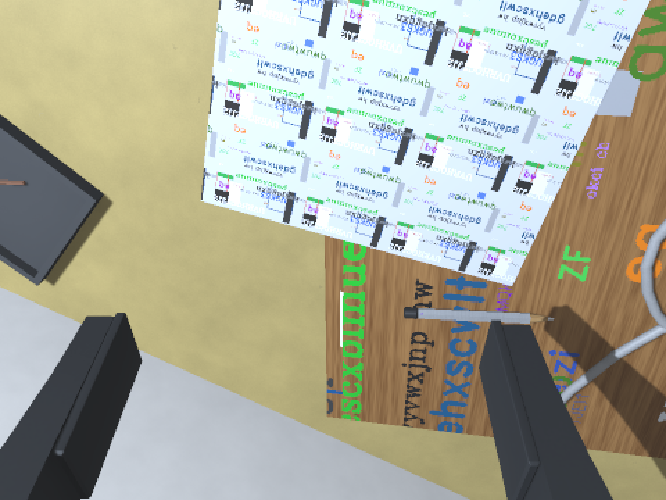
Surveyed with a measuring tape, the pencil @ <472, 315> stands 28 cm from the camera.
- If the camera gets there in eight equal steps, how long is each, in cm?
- 3.5 cm
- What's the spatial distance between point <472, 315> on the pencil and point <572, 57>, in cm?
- Approximately 12.9 cm
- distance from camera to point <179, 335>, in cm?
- Approximately 32.9 cm
